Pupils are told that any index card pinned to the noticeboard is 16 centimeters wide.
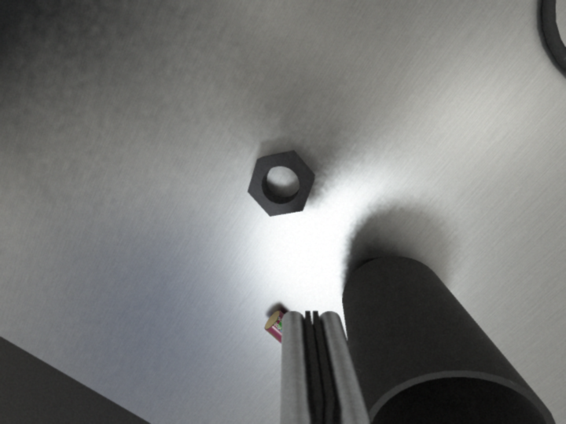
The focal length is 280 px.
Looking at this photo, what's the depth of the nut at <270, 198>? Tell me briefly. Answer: Estimated at 18.5 centimeters.
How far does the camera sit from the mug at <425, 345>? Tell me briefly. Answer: Maybe 12 centimeters.
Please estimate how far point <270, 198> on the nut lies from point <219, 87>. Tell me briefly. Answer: Estimated: 8.1 centimeters.
